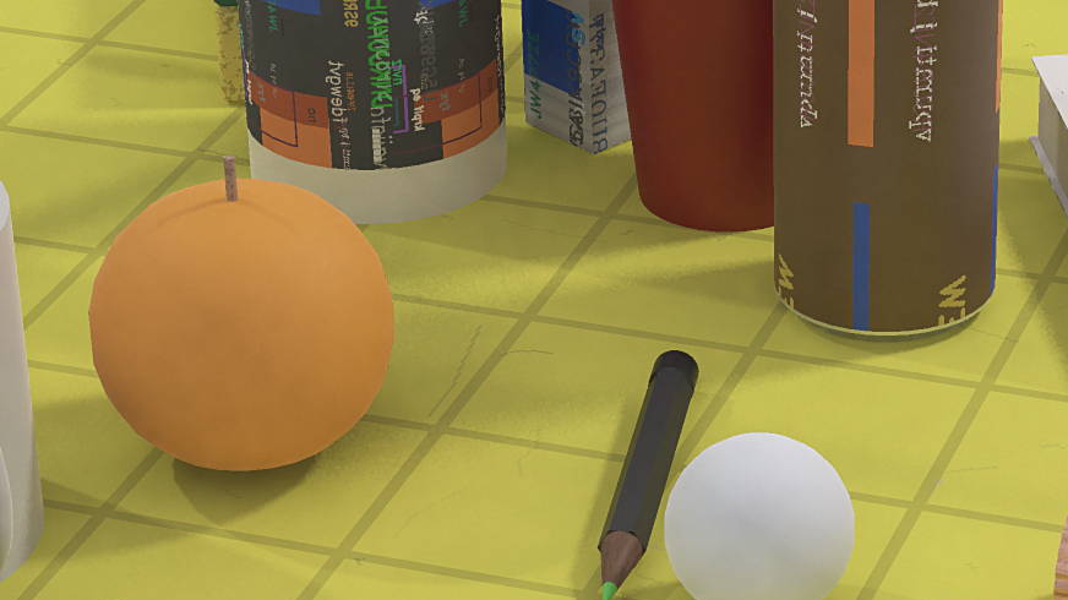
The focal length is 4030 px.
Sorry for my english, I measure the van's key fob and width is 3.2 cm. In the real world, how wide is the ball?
~3.9 cm
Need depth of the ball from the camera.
~82.1 cm
